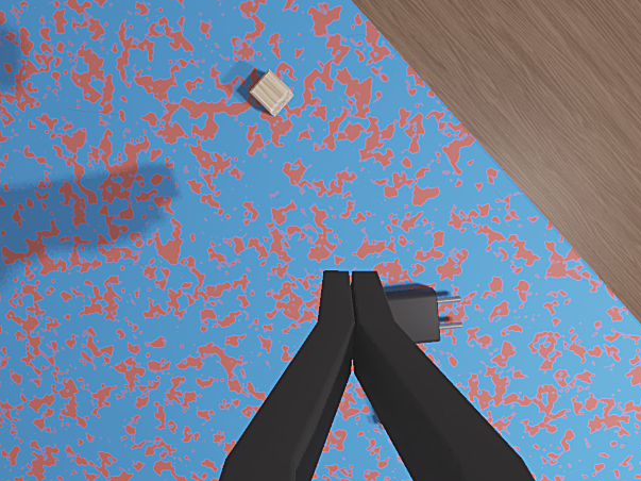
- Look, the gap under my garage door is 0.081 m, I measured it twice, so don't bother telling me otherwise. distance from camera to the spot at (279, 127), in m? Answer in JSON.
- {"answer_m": 0.296}
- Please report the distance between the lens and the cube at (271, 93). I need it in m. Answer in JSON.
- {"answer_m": 0.274}
